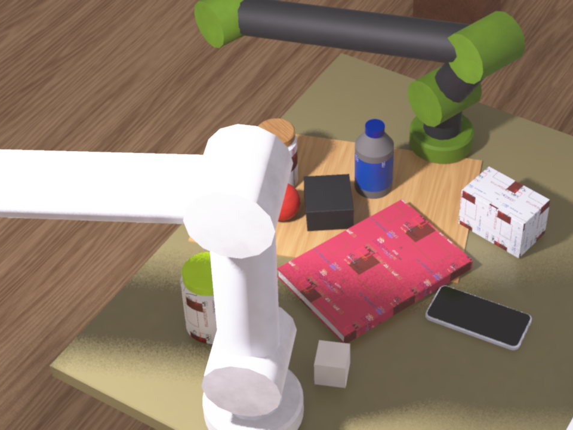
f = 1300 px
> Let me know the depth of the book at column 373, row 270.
1.89m
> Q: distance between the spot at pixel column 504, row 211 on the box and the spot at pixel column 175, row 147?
1.54m
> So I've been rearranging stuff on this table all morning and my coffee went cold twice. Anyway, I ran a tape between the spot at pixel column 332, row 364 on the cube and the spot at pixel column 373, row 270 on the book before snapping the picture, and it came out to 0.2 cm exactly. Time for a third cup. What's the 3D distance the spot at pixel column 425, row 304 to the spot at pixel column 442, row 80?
0.35m
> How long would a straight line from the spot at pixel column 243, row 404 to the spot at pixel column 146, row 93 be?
1.92m
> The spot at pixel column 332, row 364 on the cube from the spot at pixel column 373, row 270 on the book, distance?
That 0.2 cm doesn't fit this picture. I'd estimate 0.2m.
